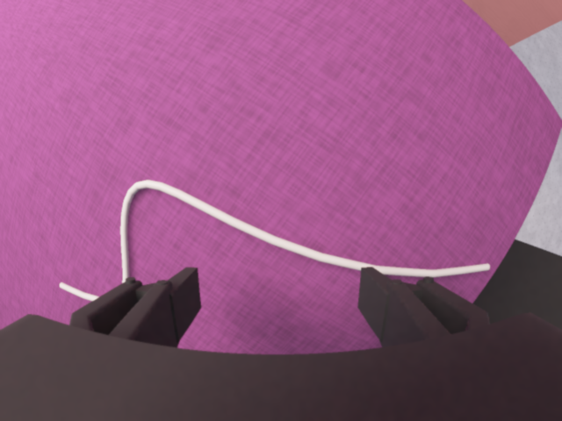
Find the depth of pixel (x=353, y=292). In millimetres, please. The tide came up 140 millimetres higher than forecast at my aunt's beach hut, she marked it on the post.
Pixel (x=353, y=292) sits 162 millimetres from the camera.
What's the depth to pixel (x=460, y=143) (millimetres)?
The depth at pixel (x=460, y=143) is 145 millimetres.
